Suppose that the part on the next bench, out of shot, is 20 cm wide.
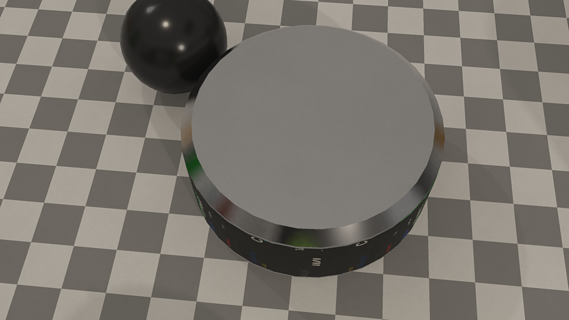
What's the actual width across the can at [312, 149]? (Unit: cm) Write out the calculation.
Depth ≈ 18.8 cm
Edge pixels: (192, 187), (440, 110)
Apparent span = √((440 − 192)² + (187 − 110)²) = 260 px
Focal length ≈ 600 px
True span = depth × apparent span / focal length = 18.8 × 260 / 600 = 8.1 cm
